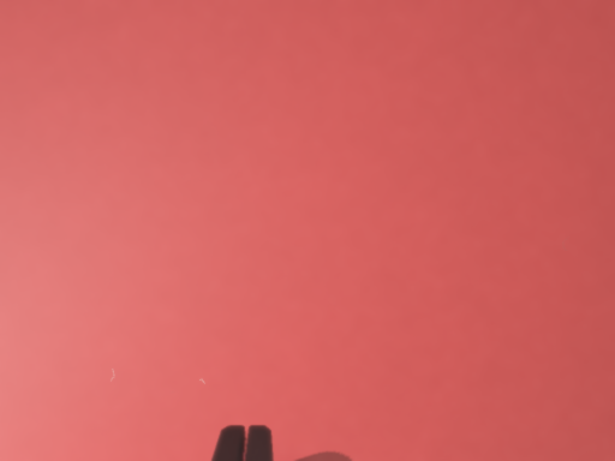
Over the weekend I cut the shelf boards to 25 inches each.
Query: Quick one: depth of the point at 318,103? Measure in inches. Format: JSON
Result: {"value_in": 6.8}
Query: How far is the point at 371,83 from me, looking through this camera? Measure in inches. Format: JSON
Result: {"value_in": 6.7}
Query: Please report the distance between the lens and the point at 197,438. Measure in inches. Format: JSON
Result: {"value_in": 10.6}
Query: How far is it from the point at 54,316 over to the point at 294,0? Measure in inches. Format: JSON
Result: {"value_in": 7.7}
